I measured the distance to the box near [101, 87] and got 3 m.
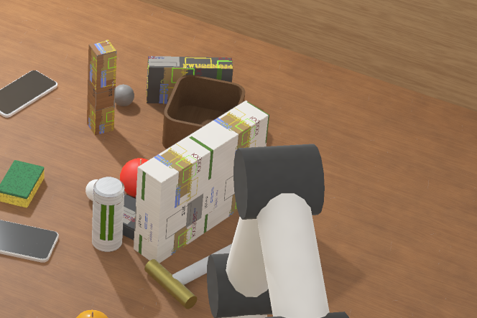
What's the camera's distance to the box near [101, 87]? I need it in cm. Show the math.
Distance ≈ 300.0 cm (from the question)
No estimate is needed, so the answer is 300.0 cm.
